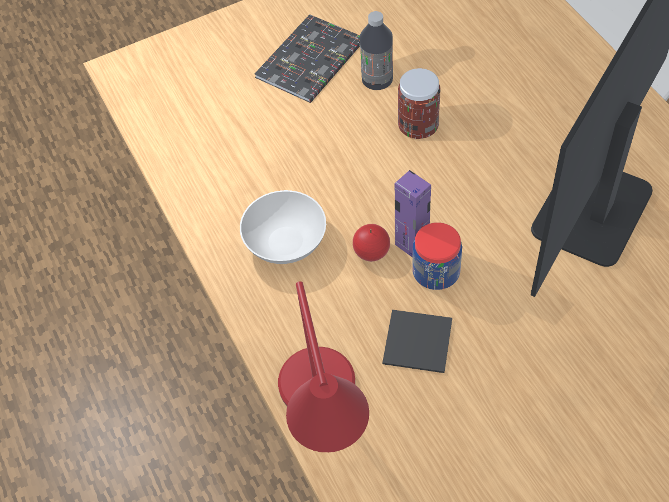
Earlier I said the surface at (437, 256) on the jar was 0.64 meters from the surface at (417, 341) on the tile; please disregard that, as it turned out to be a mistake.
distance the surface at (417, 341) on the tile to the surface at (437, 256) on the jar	0.15 meters.
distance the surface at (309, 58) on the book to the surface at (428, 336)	0.72 meters.
